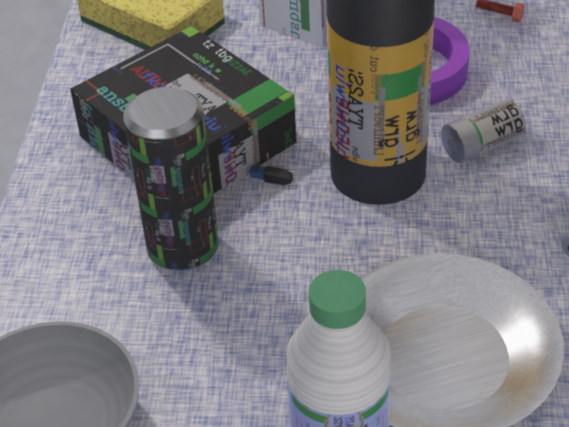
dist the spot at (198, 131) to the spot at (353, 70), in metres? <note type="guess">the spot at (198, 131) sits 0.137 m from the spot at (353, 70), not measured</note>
About 0.12 metres apart.
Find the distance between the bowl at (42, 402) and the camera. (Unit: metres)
Maybe 0.782 metres.
